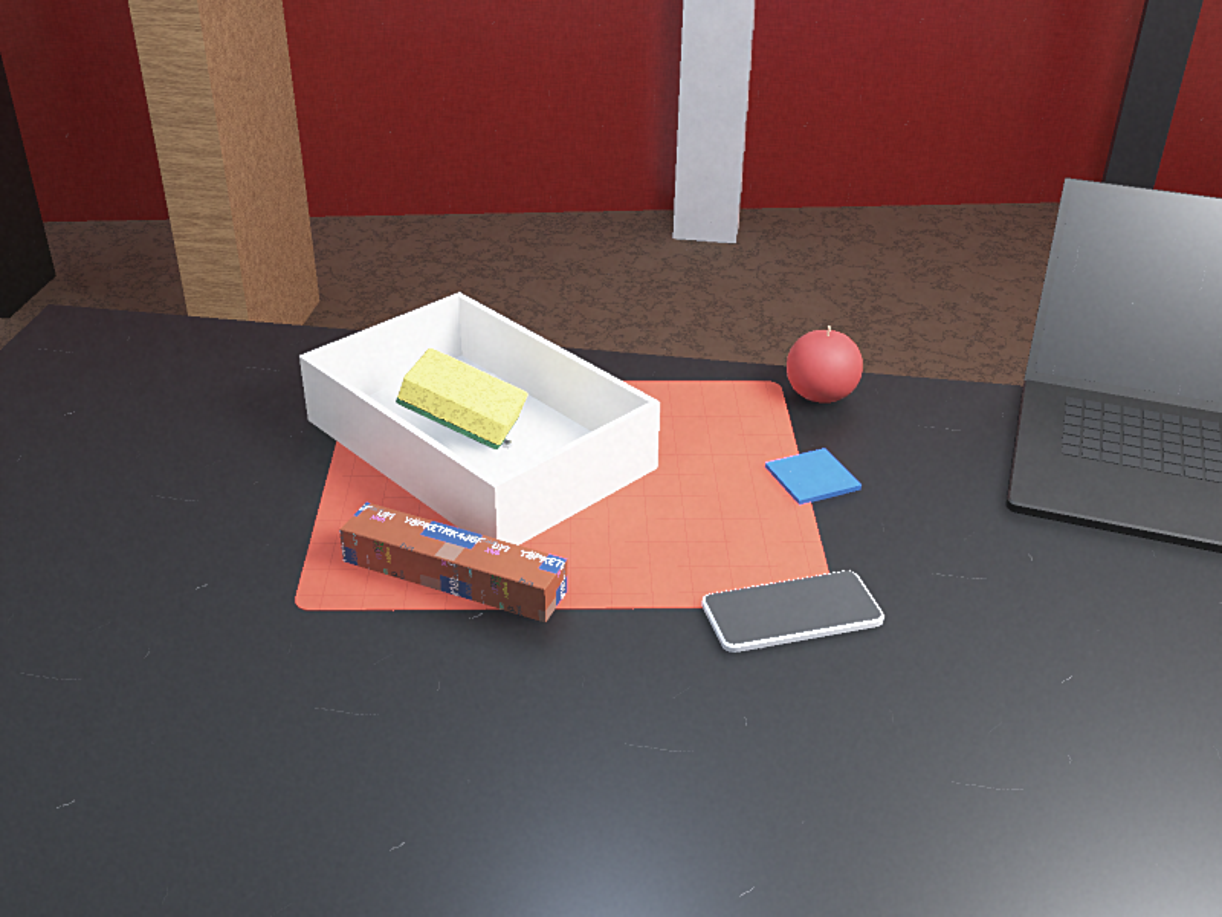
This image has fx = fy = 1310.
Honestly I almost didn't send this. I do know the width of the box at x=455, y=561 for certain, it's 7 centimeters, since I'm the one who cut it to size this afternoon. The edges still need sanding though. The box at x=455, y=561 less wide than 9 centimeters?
yes
